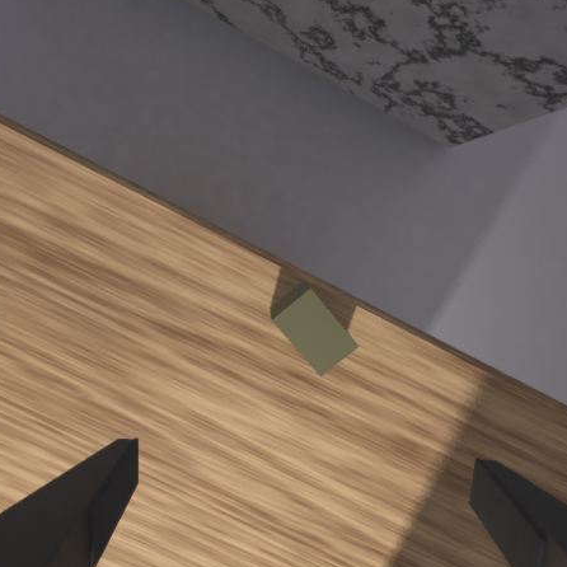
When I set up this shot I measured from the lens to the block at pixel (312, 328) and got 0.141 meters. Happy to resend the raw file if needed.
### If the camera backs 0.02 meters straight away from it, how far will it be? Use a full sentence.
Going by the figure you gave, it's 0.161 meters.

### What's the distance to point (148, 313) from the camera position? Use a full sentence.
The camera is separated from point (148, 313) by 0.155 meters.

